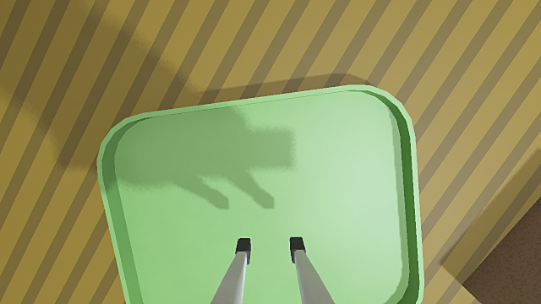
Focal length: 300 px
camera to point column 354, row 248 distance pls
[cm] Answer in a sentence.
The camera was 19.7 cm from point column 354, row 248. Seen from the camera, point column 354, row 248 lies at a depth of 19.7 cm.
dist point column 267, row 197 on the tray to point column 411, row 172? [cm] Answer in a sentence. In the real scene, point column 267, row 197 on the tray and point column 411, row 172 are separated by 8.8 cm, point to point.
